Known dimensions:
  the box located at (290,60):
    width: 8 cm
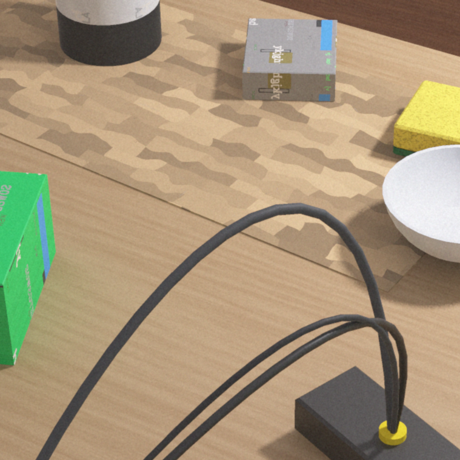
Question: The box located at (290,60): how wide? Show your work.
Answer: Actual size = 8.0 cm (given)
No estimate is needed, so the answer is 8.0 cm.
